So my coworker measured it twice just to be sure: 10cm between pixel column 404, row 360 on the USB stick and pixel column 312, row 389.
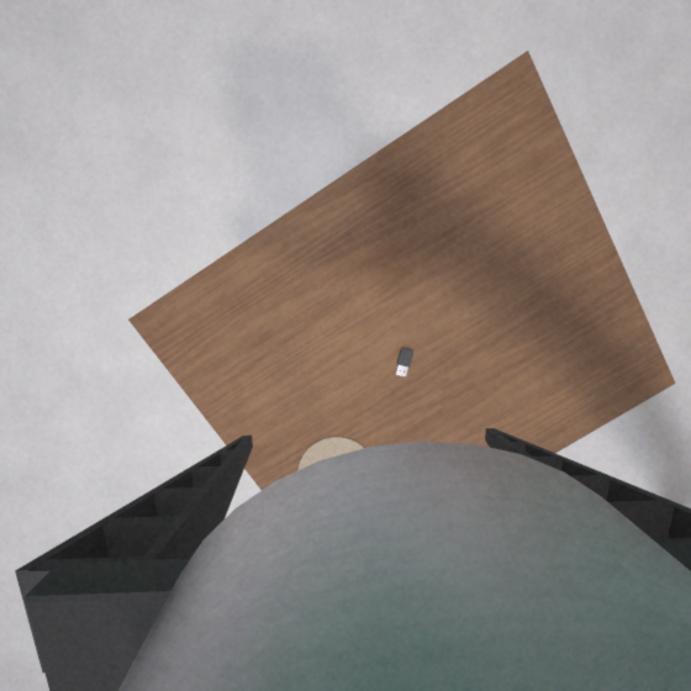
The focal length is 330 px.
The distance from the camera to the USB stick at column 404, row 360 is 33.6cm.
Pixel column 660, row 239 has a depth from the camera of 33.2cm.
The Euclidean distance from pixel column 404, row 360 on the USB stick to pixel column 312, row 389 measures 10cm.
